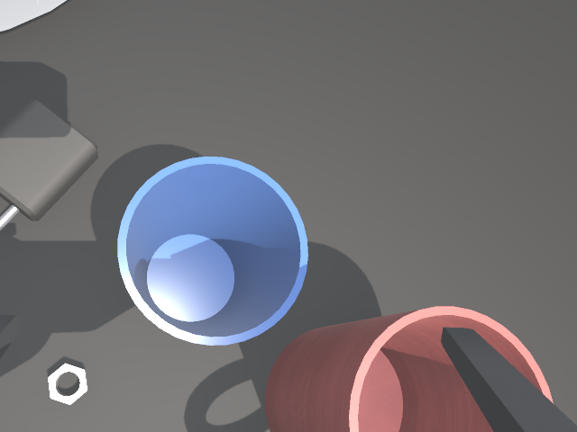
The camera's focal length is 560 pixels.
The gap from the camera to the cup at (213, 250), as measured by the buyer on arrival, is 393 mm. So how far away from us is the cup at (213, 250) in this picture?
393 mm
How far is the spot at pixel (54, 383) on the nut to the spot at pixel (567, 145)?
458 mm
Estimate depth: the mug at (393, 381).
407 mm
